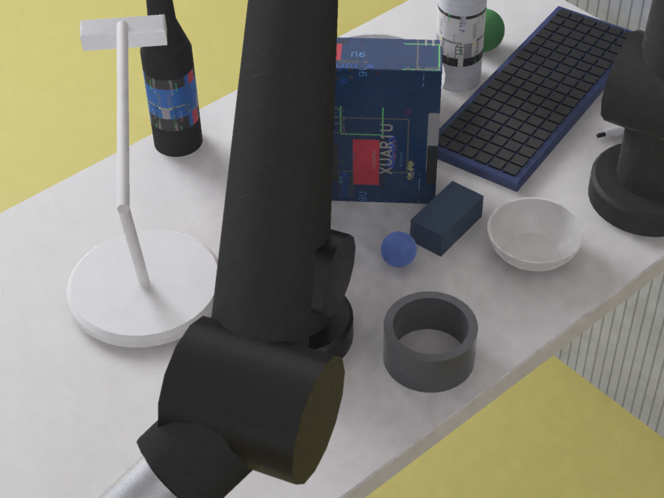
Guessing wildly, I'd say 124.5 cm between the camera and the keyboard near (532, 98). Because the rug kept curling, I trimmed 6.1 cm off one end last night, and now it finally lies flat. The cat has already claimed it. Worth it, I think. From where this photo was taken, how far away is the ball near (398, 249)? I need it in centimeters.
134.2 cm.
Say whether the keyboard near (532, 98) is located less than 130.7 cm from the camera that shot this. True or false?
False.
